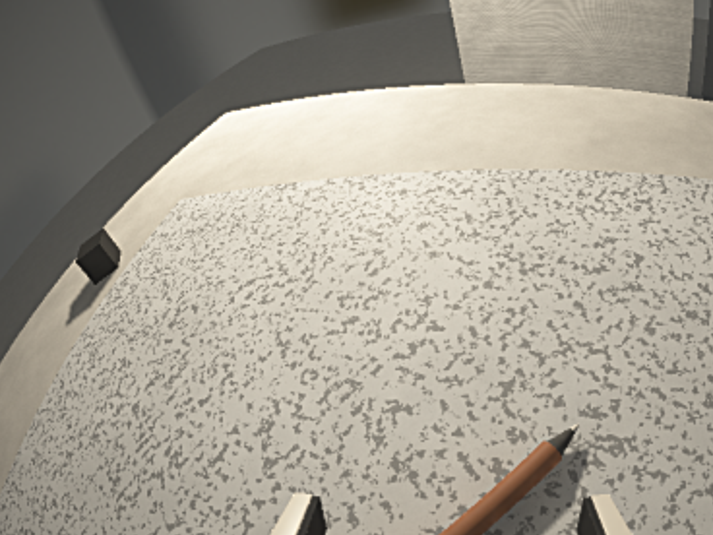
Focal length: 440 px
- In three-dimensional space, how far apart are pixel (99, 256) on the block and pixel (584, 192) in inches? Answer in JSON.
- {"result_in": 14.4}
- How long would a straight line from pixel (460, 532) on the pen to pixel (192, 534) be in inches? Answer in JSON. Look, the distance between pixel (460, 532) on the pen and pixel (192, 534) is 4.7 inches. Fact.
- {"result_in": 4.7}
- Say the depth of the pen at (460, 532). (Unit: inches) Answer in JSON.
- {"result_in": 4.7}
